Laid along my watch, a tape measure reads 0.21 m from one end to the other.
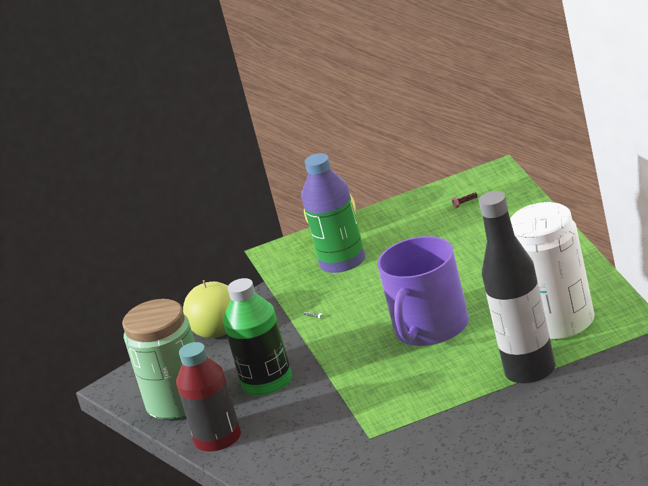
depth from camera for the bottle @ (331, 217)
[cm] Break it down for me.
Physical size ≈ 15.6 cm
Edges: (315, 154), (344, 271)
Apparent size = √((344 − 315)² + (271 − 154)²) = 121 px
Focal length ≈ 2700 px
Distance = focal length × physical size ÷ apparent size = 2700 × 15.6 ÷ 121 = 348.1 cm
